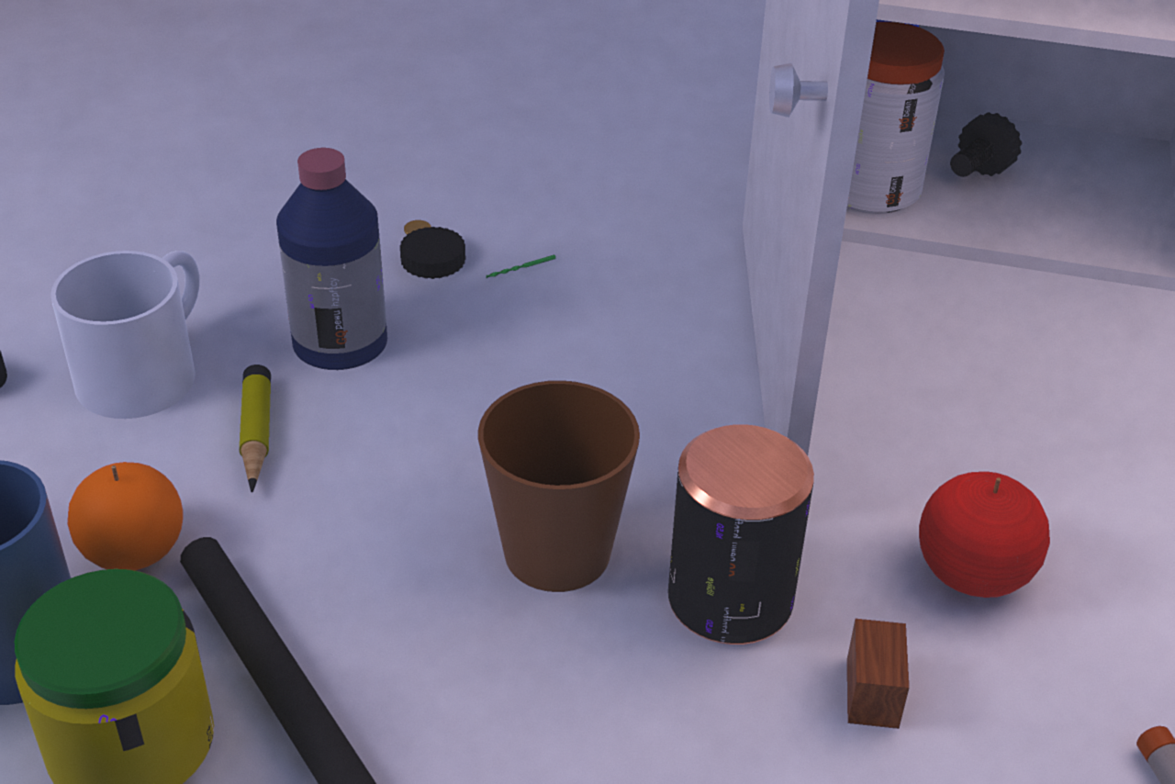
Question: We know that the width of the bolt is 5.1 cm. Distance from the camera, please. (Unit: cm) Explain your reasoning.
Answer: True span ≈ 5.1 cm, as given
Edges: (959, 145), (1021, 143)
Span in the image = √((1021 - 959)² + (145 - 143)²) = 62 px
Focal length ≈ 1540 px
Distance from the camera = focal length × true span / span in the image = 1540 × 5.1 / 62 = 126.7 cm
